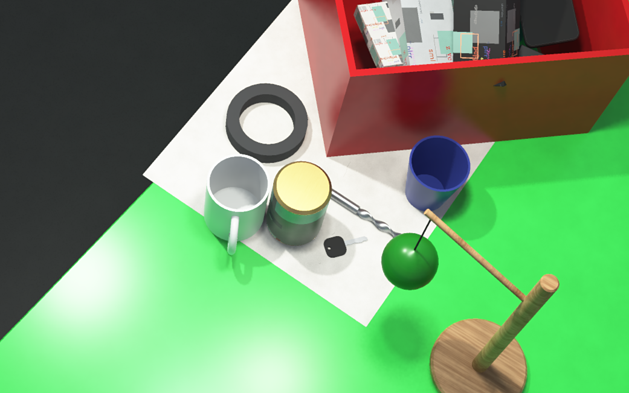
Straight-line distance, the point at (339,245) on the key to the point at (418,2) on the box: 0.3 m.
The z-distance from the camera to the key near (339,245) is 1.6 m.
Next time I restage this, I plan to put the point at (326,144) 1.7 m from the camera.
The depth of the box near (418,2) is 1.6 m.
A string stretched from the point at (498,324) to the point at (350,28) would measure 0.5 m.
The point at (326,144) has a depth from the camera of 1.6 m.
